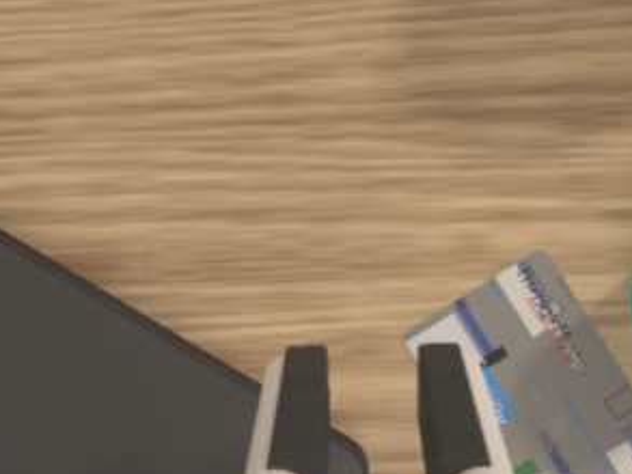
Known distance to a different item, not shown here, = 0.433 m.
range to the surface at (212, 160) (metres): 0.239
